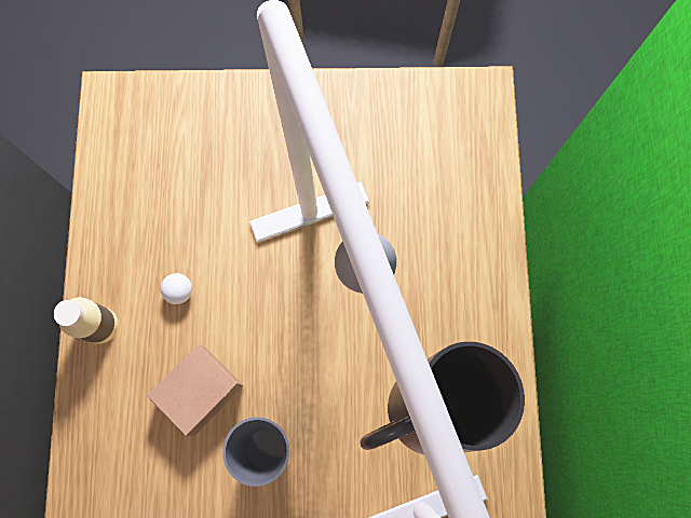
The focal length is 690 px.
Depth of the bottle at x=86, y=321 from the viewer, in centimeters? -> about 81.2 centimetres
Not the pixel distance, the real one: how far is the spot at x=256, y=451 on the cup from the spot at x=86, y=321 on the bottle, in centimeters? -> about 26 centimetres
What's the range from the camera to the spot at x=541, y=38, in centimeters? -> about 186.5 centimetres
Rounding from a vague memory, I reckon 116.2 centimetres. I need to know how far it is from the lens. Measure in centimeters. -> about 186.5 centimetres
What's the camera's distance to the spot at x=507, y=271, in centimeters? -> about 91.4 centimetres
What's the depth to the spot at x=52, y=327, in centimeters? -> about 142.2 centimetres
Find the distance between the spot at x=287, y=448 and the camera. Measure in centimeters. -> about 77.1 centimetres
